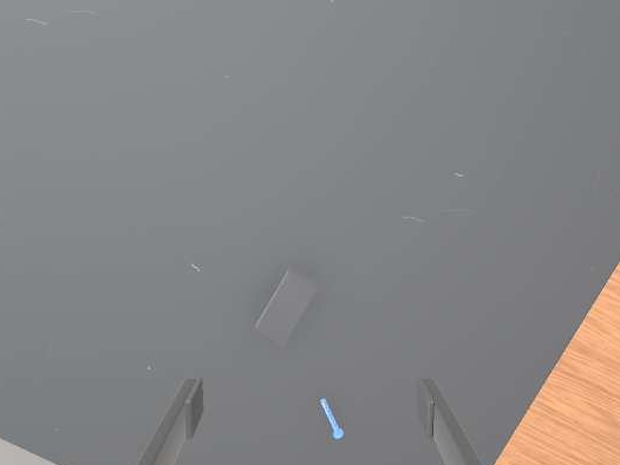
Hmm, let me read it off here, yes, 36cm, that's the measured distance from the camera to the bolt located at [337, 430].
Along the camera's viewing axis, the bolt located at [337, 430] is 36cm out.
